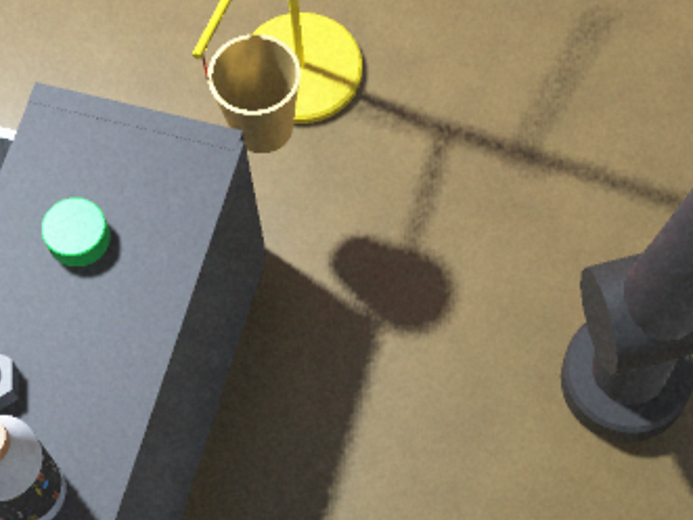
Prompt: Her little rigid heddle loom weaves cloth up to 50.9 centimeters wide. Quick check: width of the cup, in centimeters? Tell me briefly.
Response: Around 6.7 centimeters across.

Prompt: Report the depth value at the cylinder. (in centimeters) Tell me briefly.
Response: 108.9 centimeters from the camera.

